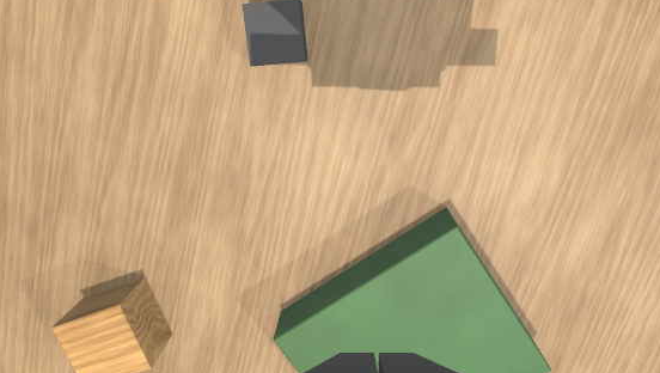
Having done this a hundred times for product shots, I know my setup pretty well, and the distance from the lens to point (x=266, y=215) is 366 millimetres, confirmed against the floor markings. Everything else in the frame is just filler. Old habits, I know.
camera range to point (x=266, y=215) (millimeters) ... 366
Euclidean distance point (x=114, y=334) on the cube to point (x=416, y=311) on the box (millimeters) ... 180
